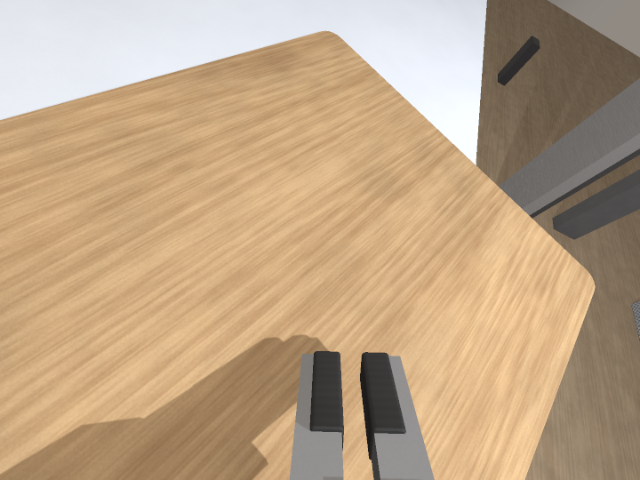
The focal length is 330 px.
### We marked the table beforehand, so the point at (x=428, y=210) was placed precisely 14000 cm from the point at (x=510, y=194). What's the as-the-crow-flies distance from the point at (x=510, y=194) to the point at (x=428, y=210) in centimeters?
That 14000 cm doesn't fit this picture. I'd estimate 151.4 cm.

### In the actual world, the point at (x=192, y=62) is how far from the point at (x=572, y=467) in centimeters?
153.5 cm

